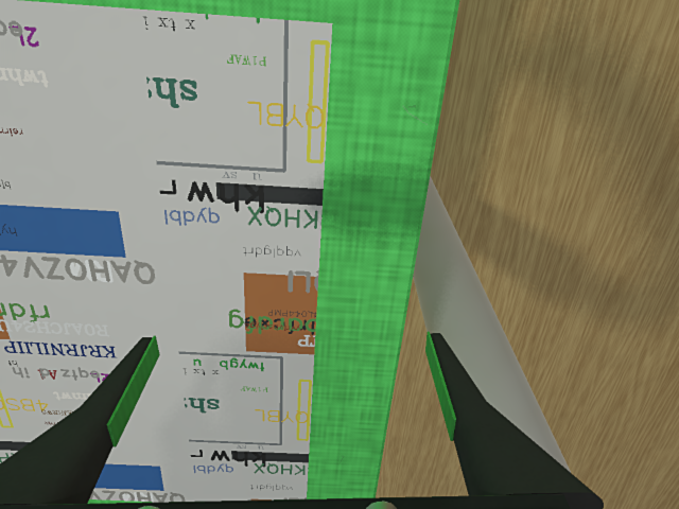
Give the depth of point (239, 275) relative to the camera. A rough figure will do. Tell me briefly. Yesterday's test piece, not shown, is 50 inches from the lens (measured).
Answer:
Estimated at 10 inches.
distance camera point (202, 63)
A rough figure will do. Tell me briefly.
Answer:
Around 8 inches.
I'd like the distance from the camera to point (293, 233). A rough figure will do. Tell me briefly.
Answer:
Depth: 9 inches.
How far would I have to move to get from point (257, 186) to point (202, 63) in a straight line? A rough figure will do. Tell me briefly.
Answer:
~2 inches
